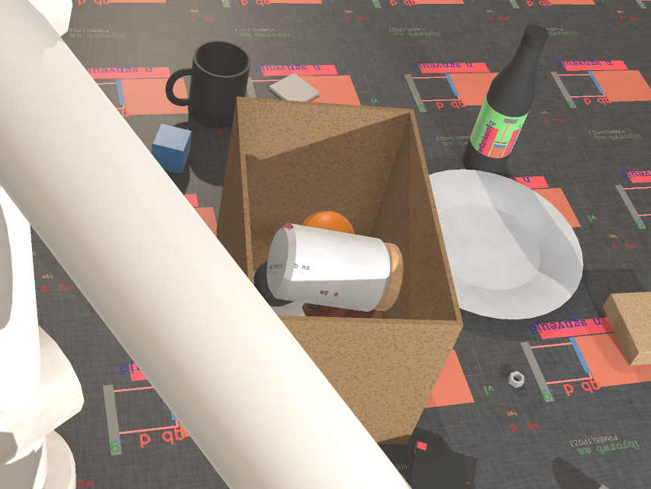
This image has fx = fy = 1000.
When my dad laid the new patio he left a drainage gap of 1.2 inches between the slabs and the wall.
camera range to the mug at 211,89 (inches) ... 52.1
